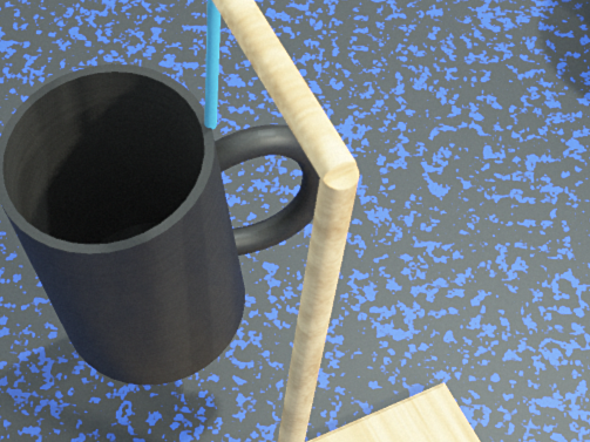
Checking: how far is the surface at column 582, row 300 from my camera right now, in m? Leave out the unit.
0.557
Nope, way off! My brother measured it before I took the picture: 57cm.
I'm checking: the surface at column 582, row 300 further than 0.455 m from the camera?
Yes
